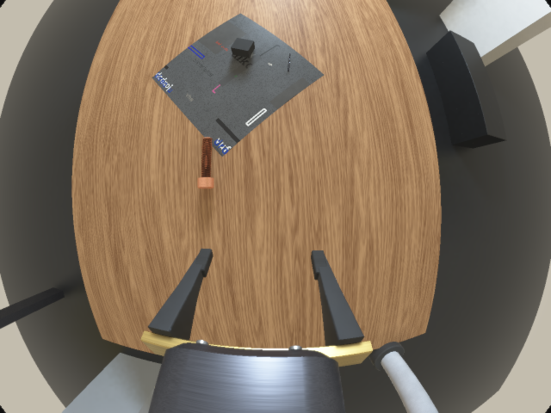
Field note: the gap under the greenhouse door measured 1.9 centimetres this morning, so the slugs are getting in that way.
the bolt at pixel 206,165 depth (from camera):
36.6 centimetres.
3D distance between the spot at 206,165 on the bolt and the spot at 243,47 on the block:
26.7 centimetres.
